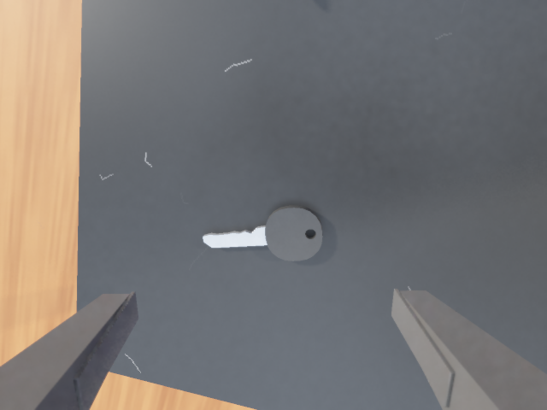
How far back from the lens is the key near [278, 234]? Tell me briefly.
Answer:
The camera is 0.135m from the key near [278, 234].
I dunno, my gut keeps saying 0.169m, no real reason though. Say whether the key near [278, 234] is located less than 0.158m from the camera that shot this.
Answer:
Yes
